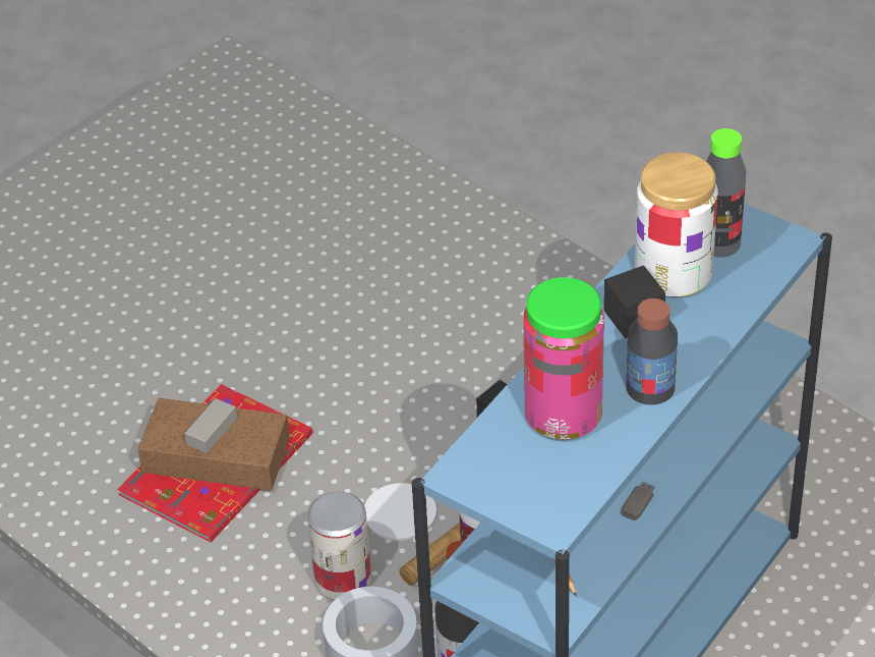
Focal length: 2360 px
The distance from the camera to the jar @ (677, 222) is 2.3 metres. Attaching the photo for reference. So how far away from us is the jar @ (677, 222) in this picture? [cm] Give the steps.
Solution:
Depth ≈ 230.0 cm (given)
So the depth is 230.0 cm.
